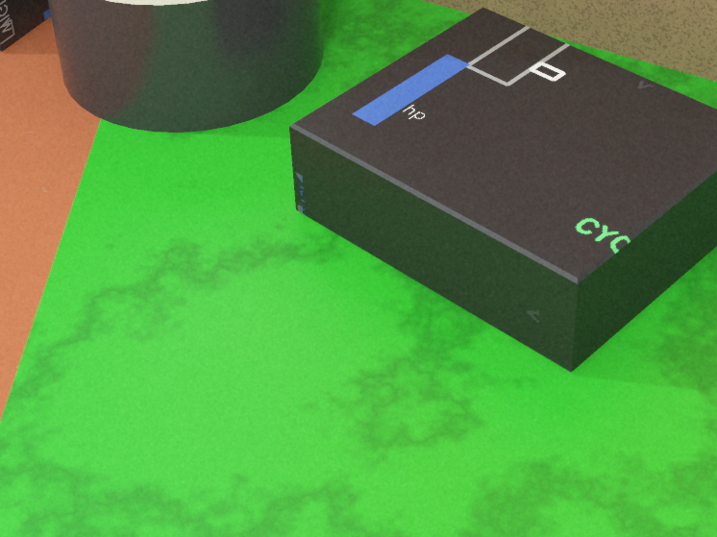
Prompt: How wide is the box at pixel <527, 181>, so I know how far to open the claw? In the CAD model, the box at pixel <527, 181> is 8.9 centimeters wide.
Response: 8.9 centimeters

